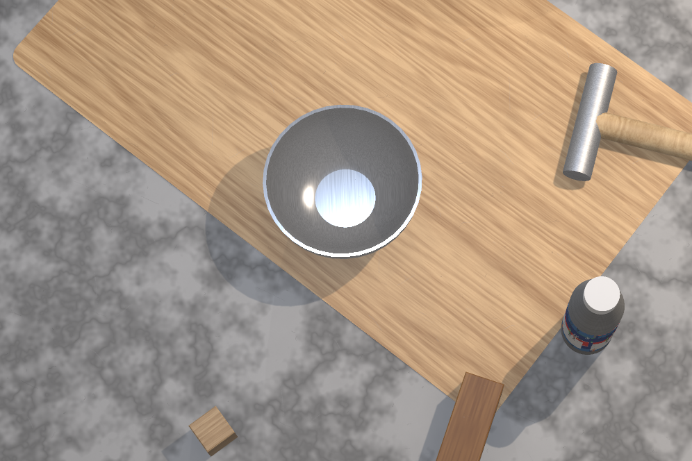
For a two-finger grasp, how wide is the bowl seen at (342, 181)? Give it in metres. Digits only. 0.14
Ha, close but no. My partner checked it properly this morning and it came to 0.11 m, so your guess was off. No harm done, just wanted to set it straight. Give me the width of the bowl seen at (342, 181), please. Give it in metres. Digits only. 0.11
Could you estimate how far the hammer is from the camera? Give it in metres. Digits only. 1.24
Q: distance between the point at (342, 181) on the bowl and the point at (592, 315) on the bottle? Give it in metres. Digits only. 0.22
